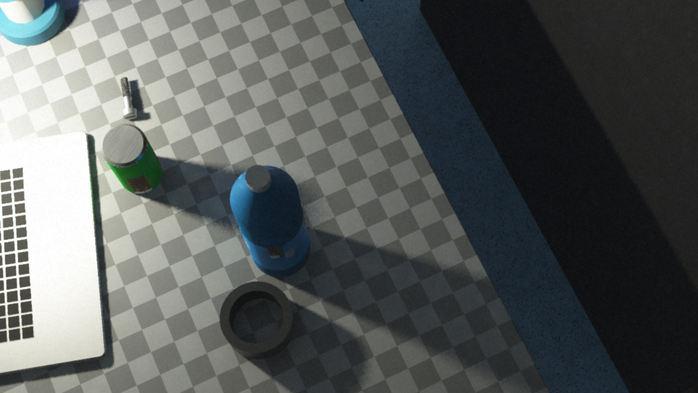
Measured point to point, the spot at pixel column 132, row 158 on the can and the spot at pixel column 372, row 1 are 125 cm apart.
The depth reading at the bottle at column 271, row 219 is 133 cm.
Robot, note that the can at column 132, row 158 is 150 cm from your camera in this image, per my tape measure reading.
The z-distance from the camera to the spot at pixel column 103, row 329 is 154 cm.
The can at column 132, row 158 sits 150 cm from the camera.
